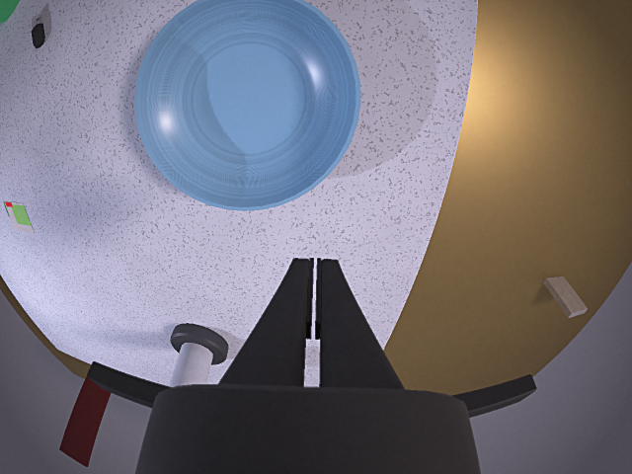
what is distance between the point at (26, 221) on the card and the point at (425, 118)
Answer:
21.2 inches
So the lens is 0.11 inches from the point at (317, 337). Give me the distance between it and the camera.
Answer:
0.11 inches can't be right. It looks like about 3 inches.
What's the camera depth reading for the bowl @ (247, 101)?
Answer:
6.5 inches
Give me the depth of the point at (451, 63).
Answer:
5.8 inches
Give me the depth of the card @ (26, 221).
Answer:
8.4 inches
